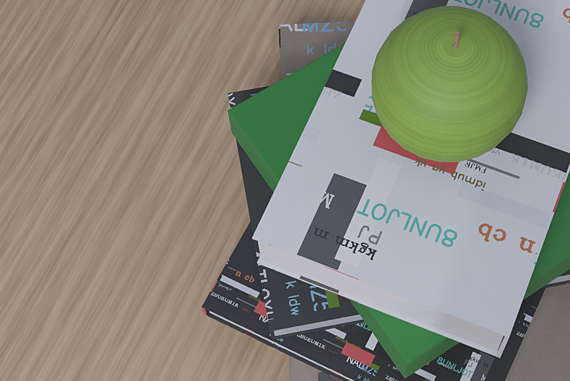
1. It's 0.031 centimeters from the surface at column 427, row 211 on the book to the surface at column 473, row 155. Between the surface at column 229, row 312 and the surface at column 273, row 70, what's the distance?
18.1 centimeters
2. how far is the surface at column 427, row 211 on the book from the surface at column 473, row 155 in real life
Roughly 3.7 centimeters. The 0.031 centimeters figure must have the wrong number or unit.
